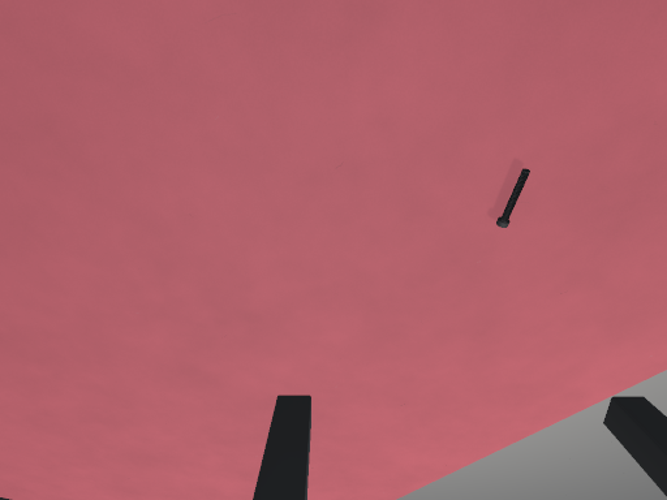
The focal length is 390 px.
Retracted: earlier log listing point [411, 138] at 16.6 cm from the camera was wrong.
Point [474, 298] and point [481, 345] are 5 cm apart.
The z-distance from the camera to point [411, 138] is 18.3 cm.
